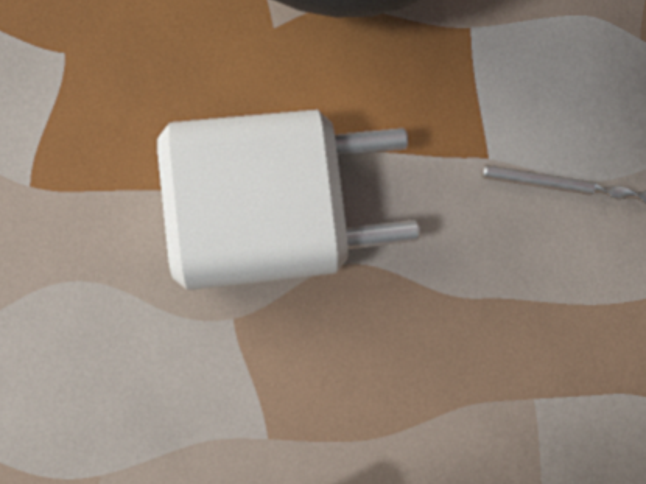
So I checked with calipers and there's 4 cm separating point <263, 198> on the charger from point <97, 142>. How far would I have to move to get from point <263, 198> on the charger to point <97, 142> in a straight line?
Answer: 4 cm.
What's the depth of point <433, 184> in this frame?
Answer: 13 cm.
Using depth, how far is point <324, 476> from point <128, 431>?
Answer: 4 cm.
